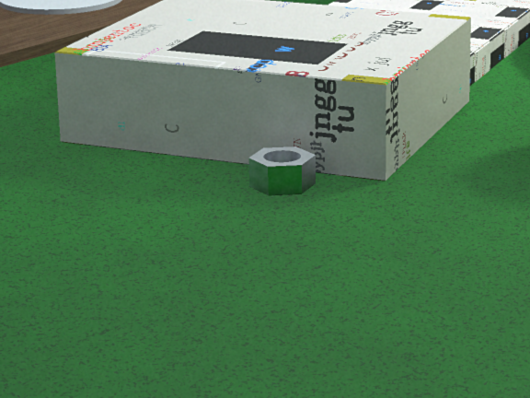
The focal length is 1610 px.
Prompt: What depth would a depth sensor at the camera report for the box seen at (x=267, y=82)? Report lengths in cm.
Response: 90.9 centimeters

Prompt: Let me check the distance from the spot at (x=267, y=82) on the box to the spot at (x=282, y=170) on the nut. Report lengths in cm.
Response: 6 centimeters

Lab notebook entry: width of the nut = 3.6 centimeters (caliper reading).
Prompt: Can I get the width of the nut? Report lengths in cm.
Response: 3.6 centimeters

